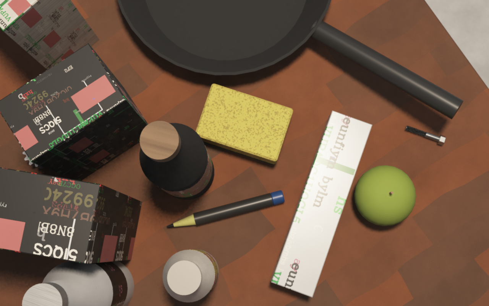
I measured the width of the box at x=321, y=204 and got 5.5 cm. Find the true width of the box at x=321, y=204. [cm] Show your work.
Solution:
Actual size = 5.5 cm (your figure)
There's nothing to calculate: the width is 5.5 cm.
